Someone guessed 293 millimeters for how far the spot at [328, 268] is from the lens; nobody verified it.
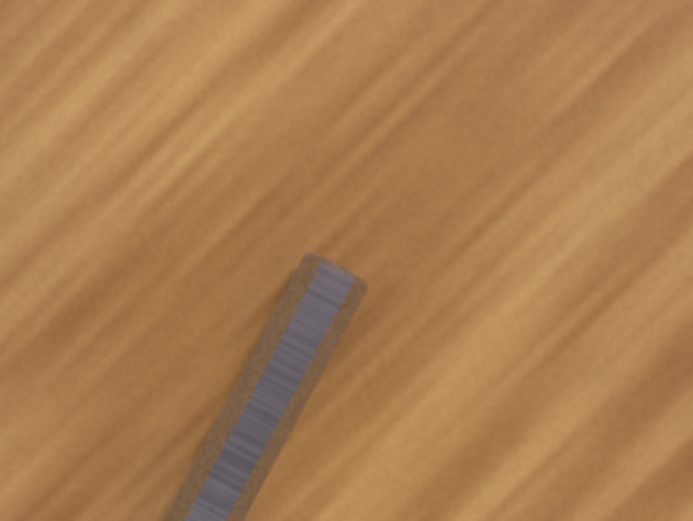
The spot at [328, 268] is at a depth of 183 millimeters.
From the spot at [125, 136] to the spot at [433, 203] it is 39 millimeters.
